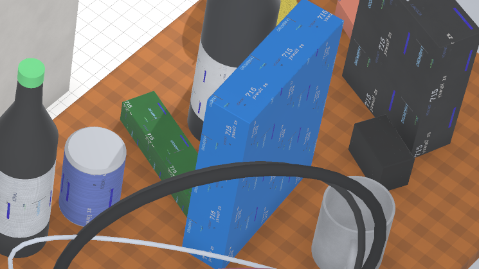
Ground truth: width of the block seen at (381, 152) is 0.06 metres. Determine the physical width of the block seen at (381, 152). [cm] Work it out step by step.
Real size ≈ 6.0 cm (as stated)
No estimate is needed, so the answer is 6.0 cm.
